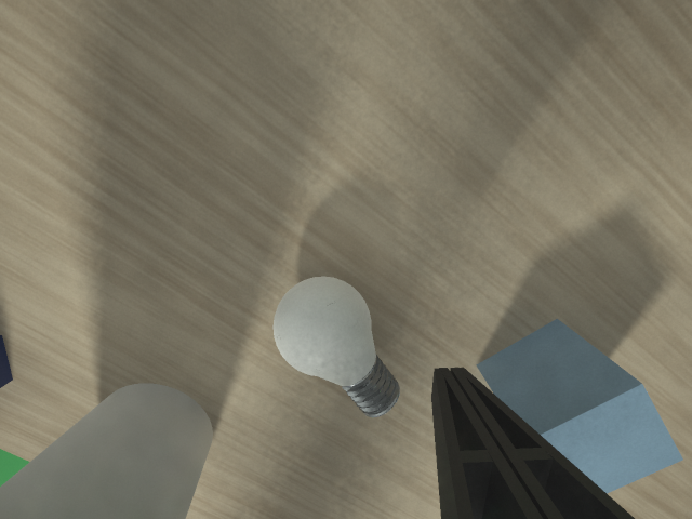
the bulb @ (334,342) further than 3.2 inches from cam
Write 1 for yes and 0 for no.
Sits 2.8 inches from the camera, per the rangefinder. 0
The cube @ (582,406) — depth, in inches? 2.9 inches.
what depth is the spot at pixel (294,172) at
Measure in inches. It's 3.3 inches away.
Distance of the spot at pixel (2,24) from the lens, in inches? The camera is 2.9 inches from the spot at pixel (2,24).
